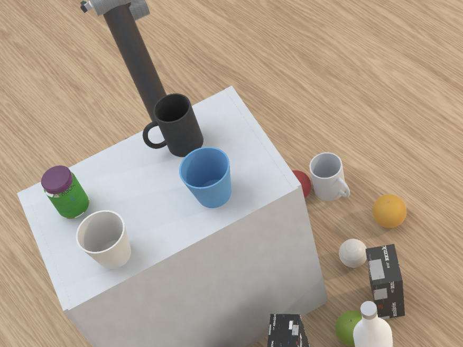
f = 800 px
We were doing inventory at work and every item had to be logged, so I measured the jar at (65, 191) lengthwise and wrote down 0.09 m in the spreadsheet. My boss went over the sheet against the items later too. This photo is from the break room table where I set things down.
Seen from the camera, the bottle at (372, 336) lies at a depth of 1.3 m.
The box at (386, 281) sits 1.41 m from the camera.
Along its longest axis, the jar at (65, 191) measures 0.09 m.
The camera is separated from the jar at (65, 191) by 1.23 m.
